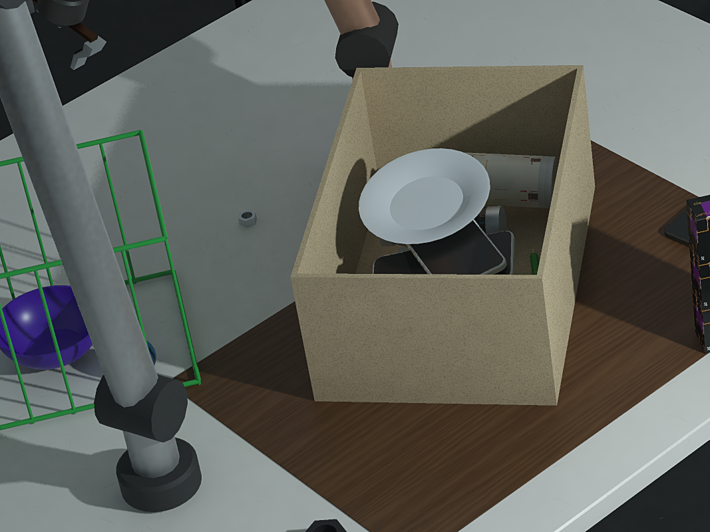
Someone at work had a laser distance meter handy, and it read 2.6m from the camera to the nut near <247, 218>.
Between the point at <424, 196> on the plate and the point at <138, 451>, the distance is 0.4m.
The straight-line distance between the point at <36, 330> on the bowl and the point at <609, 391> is 0.6m.
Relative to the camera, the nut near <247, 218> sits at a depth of 2.6m.
